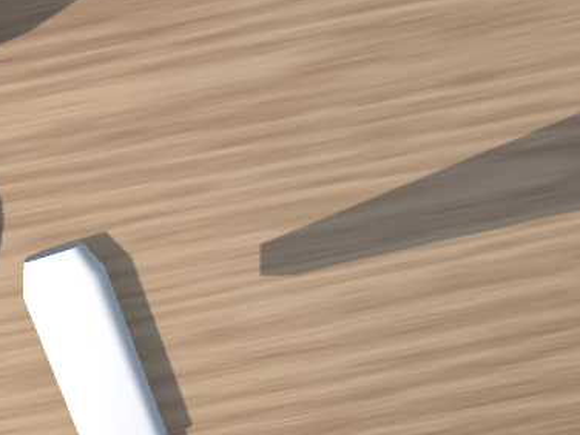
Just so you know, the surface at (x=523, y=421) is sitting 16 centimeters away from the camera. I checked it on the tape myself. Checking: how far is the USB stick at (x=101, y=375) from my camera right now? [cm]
14.7 centimeters
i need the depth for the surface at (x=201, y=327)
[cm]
15.2 centimeters
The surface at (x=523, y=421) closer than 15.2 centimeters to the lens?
no
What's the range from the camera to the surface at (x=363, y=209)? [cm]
14.9 centimeters
